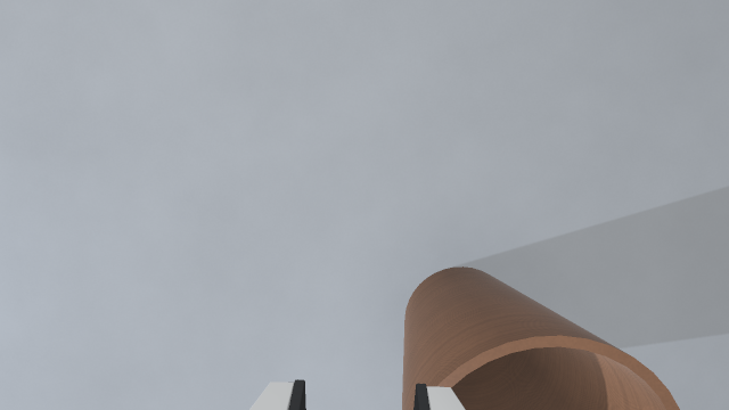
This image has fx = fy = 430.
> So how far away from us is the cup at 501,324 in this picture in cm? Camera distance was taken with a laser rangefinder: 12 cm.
12 cm.
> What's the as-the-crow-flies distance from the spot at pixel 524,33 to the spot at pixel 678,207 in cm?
11 cm.
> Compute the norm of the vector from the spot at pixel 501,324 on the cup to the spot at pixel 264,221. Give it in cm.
12.1 cm.
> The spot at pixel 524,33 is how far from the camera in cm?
19.1 cm.
